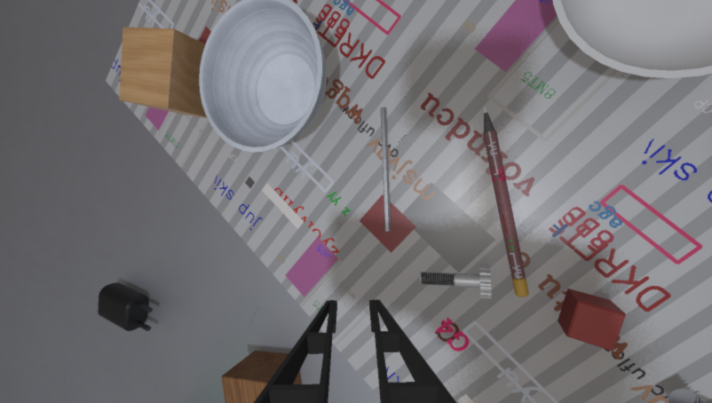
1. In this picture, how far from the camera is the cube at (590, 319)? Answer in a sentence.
It's about 14.4 centimetres away.
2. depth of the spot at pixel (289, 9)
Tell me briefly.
Roughly 17.9 centimetres from the viewpoint.
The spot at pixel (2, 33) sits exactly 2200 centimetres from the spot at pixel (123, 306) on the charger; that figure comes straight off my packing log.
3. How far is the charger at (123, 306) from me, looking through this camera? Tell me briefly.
27.8 centimetres, roughly.
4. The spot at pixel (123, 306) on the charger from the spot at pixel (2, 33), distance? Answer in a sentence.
That 2200 centimetres doesn't fit this picture. I'd estimate 36.6 centimetres.
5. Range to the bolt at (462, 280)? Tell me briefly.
17.1 centimetres or so.
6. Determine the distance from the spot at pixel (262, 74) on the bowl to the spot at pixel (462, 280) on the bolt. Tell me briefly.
Roughly 19.7 centimetres.
